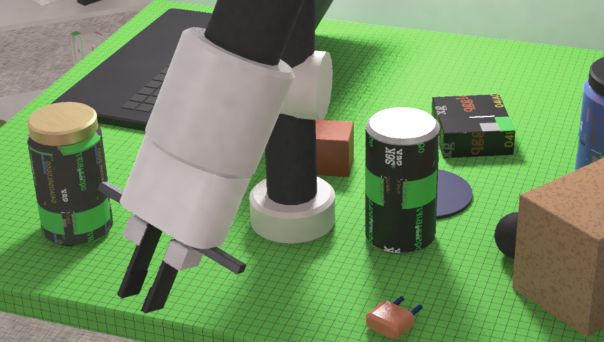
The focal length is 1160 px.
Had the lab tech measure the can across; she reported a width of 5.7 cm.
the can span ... 11.8 cm
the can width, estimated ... 5.7 cm
